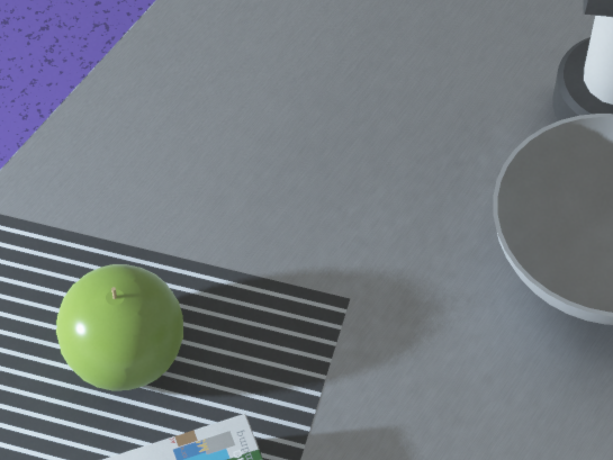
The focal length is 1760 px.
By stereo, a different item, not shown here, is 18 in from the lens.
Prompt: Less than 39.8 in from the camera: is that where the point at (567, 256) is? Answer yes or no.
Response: no

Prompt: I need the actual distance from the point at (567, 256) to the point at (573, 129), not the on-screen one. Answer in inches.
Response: ~3.4 in

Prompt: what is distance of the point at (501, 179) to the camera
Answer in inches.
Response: ~45.7 in

